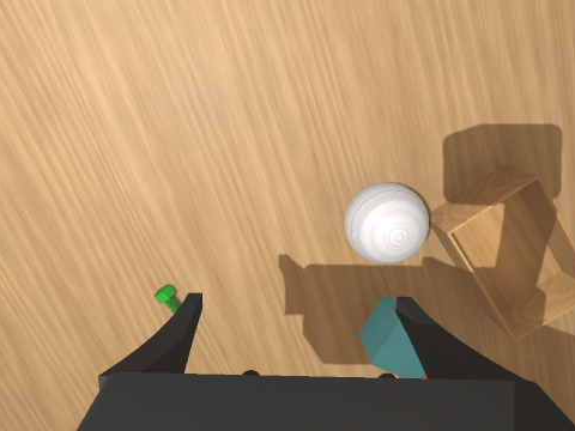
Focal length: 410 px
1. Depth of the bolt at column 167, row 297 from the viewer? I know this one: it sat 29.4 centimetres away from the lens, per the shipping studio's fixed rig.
29.4 centimetres
